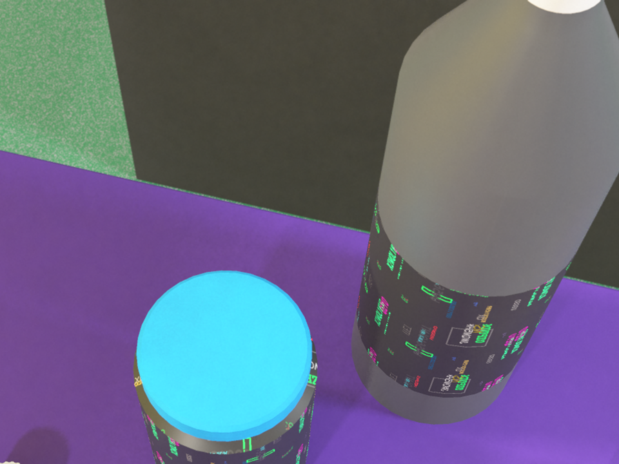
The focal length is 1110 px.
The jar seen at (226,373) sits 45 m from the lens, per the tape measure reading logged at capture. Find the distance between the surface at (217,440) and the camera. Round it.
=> Approximately 45 cm.
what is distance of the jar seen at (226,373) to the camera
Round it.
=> Roughly 45 cm. The 45 m figure must have the wrong number or unit.
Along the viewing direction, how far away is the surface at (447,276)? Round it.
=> Approximately 44 cm.
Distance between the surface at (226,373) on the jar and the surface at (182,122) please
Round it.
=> Approximately 81 cm.
